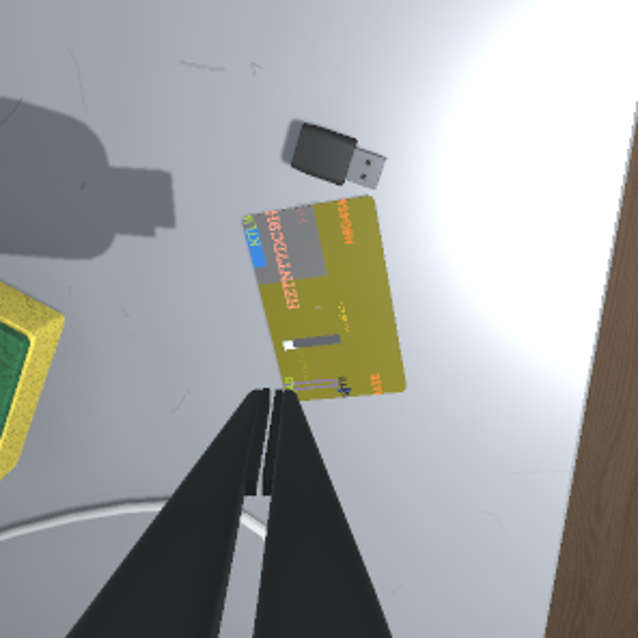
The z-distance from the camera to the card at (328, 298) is 217 mm.
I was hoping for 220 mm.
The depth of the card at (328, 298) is 217 mm.
